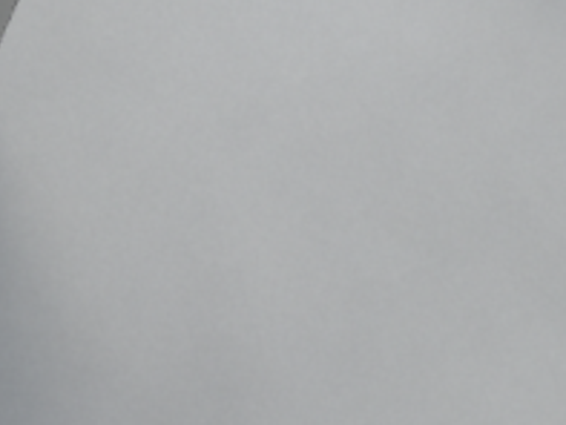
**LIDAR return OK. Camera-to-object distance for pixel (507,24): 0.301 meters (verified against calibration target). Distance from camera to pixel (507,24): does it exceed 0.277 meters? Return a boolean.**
True

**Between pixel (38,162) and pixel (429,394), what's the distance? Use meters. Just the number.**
0.087

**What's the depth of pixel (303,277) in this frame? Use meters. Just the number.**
0.271

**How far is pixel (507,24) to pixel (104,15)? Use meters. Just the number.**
0.086

